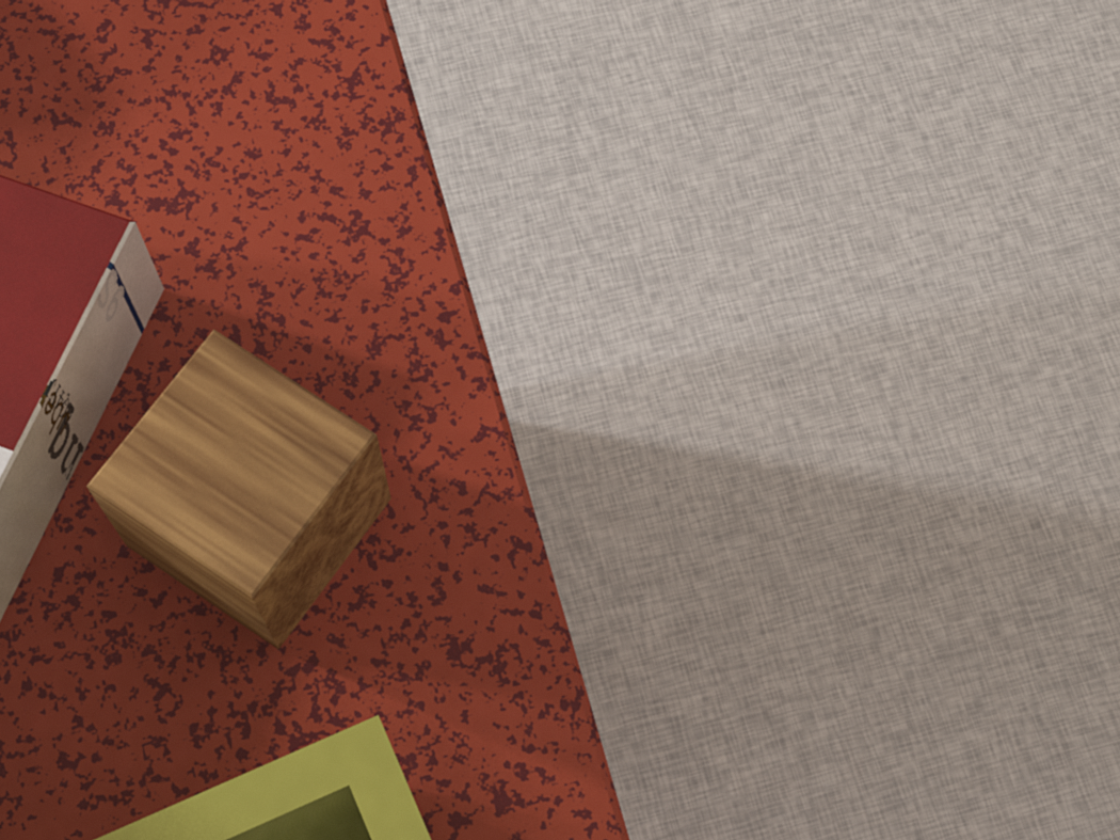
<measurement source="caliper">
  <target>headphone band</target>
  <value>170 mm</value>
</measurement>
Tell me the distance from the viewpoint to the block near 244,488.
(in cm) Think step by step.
Real span ≈ 5.8 cm
Edge pixels: (147, 412), (344, 560)
Apparent span = √((344 - 147)² + (560 - 412)²) = 246 px
Focal length ≈ 1920 px
Depth = focal length × real span / apparent span = 1920 × 5.8 / 246 = 45.3 cm
